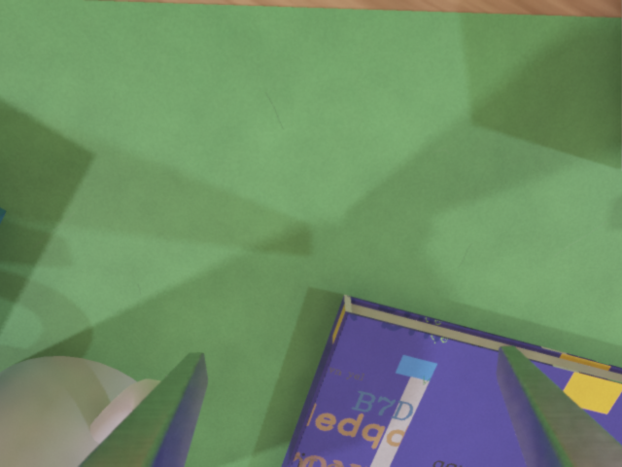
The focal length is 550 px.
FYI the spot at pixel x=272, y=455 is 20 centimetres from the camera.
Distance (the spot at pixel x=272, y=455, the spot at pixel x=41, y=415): 8 centimetres
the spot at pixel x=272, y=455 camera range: 20 centimetres
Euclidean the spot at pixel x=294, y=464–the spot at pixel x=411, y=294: 7.1 centimetres
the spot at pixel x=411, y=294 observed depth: 17.2 centimetres
